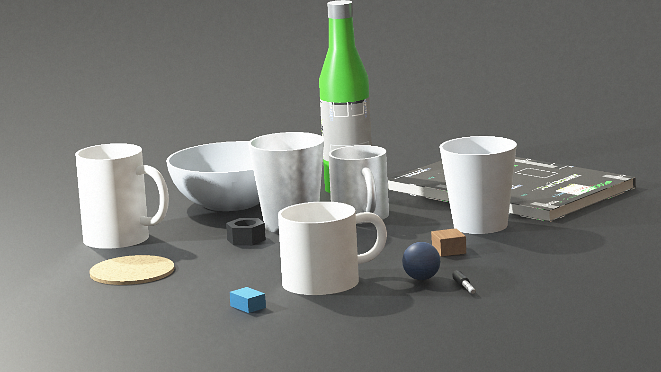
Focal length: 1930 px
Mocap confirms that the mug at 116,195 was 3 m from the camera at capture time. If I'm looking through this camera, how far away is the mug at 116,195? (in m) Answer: 3 m
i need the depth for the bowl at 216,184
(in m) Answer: 3.12 m
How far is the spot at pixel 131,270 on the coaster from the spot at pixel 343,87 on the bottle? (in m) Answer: 0.53 m
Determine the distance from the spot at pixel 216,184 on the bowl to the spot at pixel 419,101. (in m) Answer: 0.87 m
